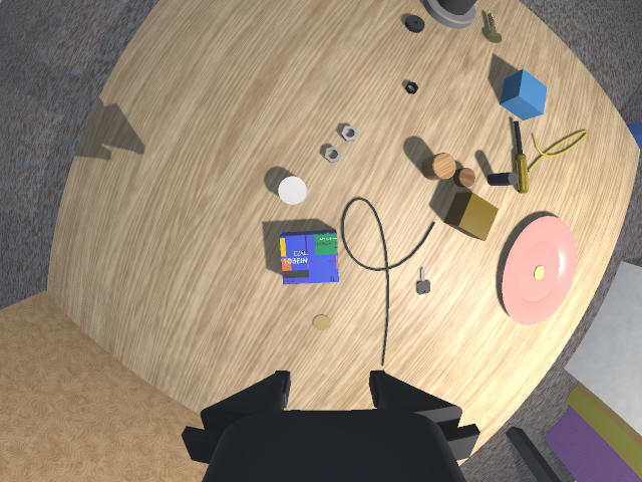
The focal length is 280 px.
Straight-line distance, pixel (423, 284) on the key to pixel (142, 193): 450 mm.
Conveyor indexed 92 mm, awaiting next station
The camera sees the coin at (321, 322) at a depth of 398 mm.
